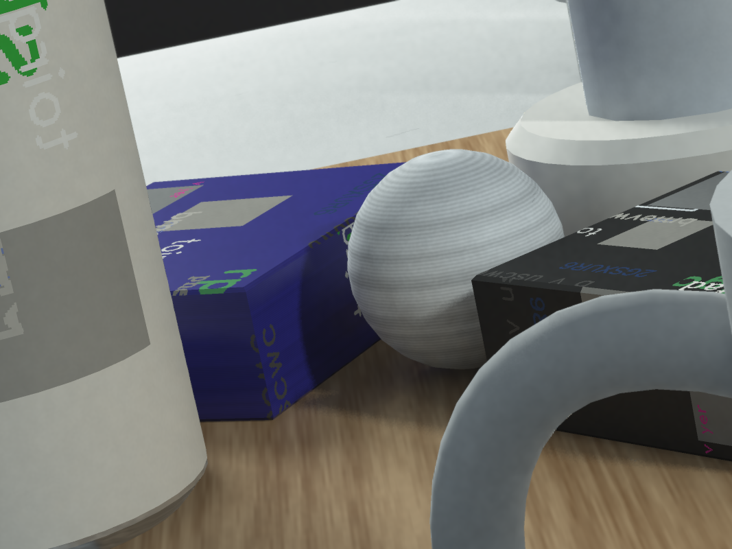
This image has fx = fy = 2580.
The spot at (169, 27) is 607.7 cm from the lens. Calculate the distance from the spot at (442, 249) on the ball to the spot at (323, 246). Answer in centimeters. 5.5
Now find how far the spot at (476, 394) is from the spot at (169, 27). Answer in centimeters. 578.3
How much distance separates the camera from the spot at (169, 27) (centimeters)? 607.7
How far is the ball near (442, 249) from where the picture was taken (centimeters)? 63.6
